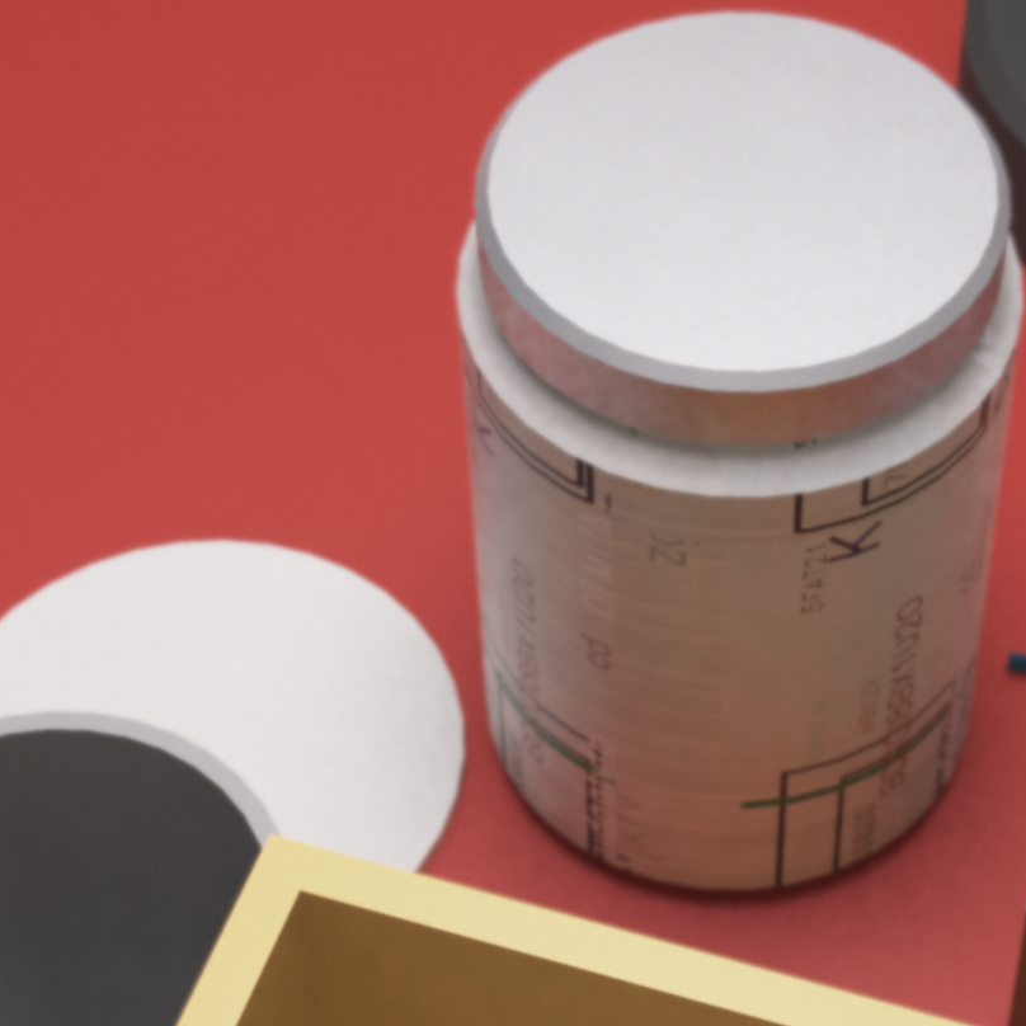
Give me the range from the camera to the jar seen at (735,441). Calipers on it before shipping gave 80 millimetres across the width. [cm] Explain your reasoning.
True size ≈ 8.0 cm (as stated)
Edges: (466, 416), (998, 484)
Apparent size = √((998 − 466)² + (484 − 416)²) = 536 px
Focal length ≈ 3130 px
Depth = focal length × true size ÷ apparent size = 3130 × 8.0 ÷ 536 = 46.7 cm
